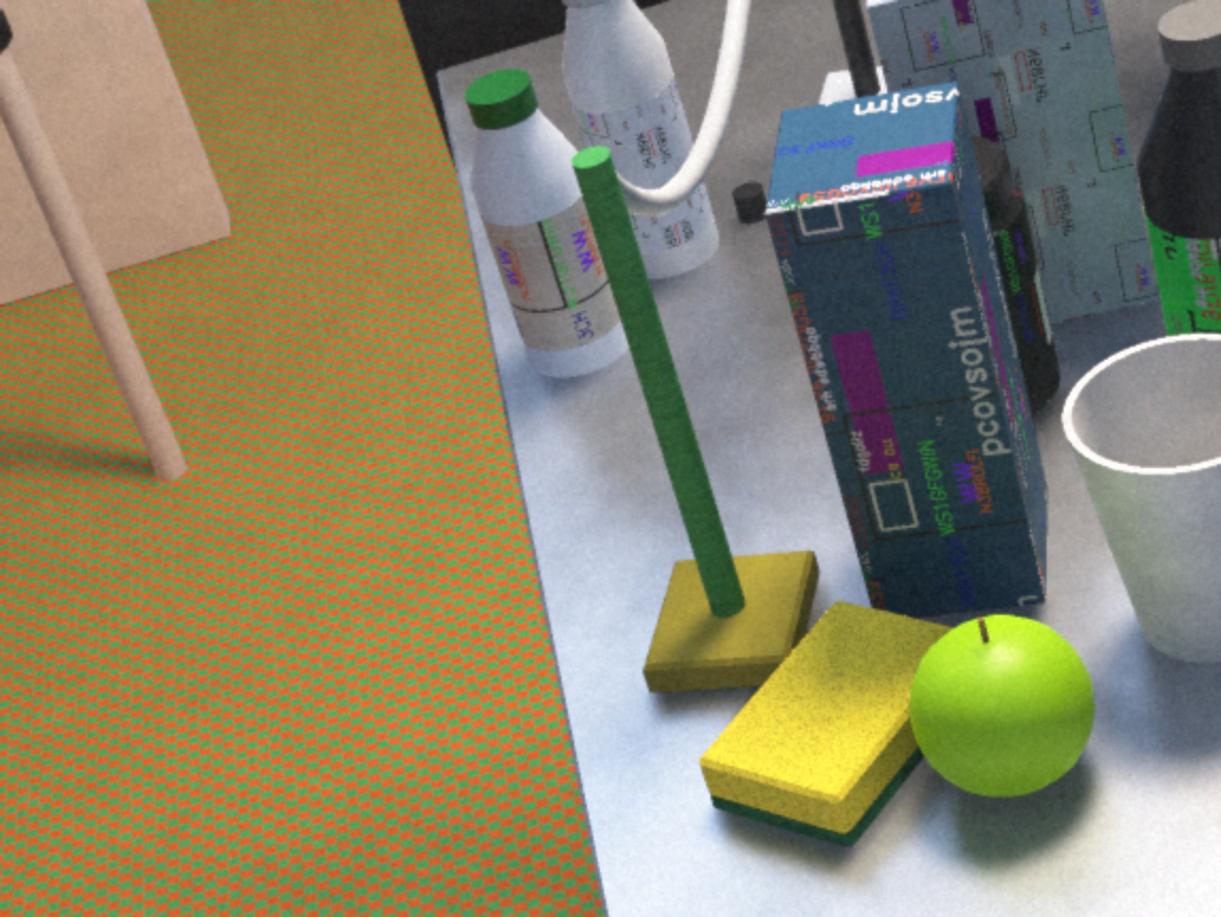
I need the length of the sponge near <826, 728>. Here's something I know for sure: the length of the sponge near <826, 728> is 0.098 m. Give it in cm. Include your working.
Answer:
Real span = 9.8 cm (as stated)
There's nothing to calculate: the length is 9.8 cm.
